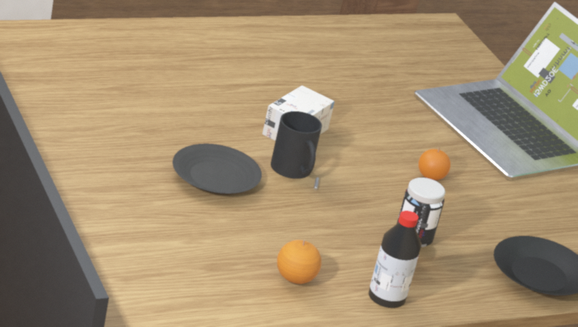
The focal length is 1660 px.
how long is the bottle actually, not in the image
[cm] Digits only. 18
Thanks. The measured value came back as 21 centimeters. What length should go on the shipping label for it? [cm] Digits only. 21
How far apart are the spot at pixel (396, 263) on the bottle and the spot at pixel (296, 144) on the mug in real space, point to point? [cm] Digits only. 47
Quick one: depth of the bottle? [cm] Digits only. 331
